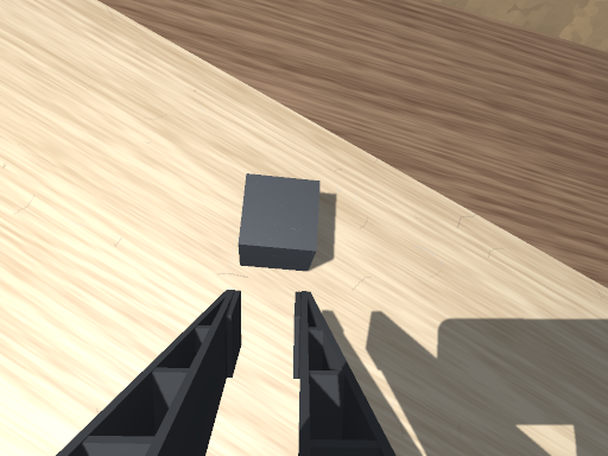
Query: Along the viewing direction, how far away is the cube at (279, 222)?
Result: Somewhere near 24.5 centimeters.
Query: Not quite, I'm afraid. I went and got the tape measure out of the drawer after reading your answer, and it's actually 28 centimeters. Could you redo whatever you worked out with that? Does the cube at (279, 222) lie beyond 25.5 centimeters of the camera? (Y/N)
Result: Y.
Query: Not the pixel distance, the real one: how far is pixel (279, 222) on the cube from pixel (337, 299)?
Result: Straight line: 6.9 centimeters.
